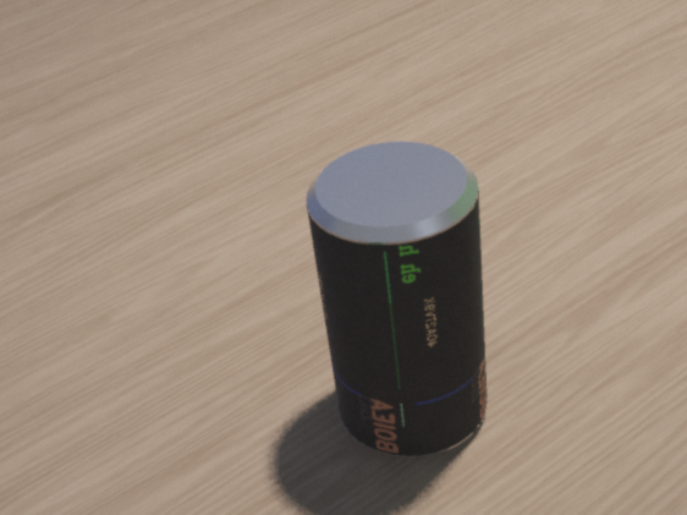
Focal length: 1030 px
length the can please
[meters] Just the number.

0.133

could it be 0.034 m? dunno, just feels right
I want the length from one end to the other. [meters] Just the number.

0.133

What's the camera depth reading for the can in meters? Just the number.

0.382

